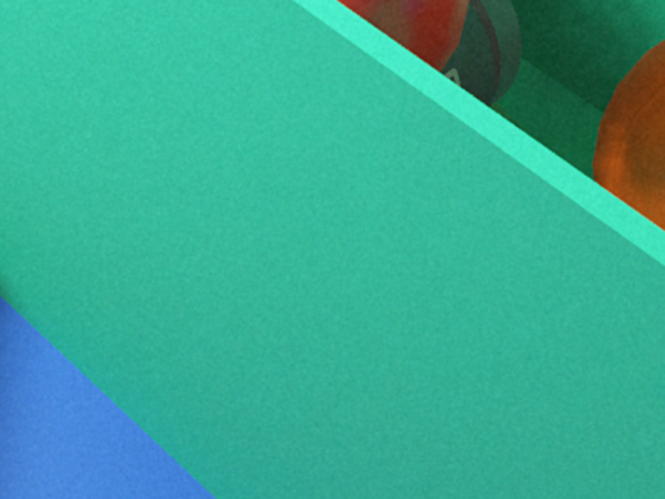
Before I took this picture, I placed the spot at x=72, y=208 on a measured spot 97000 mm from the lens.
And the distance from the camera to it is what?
That 97000 mm doesn't fit this picture. I'd estimate 407 mm.

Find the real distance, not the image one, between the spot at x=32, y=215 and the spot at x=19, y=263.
36 mm

